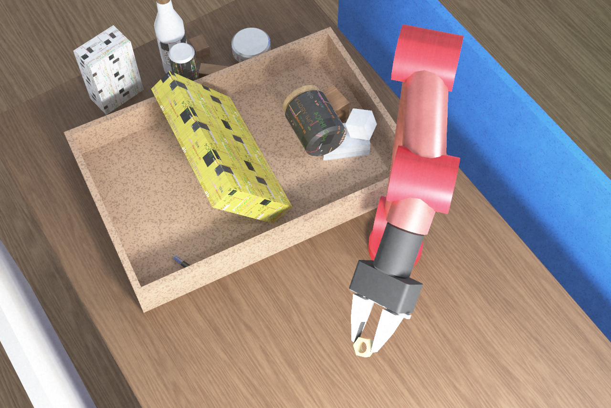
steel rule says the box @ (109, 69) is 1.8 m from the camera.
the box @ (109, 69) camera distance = 1.8 m.
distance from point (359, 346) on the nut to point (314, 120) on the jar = 0.58 m.
